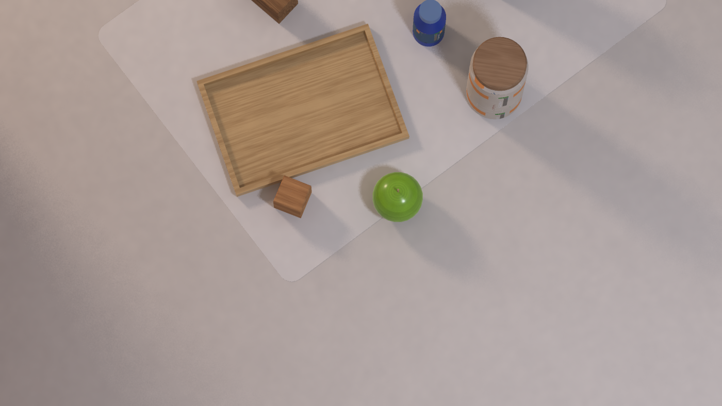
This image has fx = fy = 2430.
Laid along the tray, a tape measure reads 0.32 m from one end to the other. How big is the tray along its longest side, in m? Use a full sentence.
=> The span of the tray along its longest direction is 0.32 m.
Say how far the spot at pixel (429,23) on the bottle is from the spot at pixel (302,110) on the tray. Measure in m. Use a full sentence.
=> In the real scene, the spot at pixel (429,23) on the bottle and the spot at pixel (302,110) on the tray are separated by 0.28 m, point to point.
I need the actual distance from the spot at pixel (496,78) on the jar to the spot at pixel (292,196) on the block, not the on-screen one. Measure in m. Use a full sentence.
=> The vector from the spot at pixel (496,78) on the jar to the spot at pixel (292,196) on the block has a length of 0.41 m.
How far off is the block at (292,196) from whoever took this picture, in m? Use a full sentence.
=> Along the camera's viewing axis, the block at (292,196) is 4.2 m out.
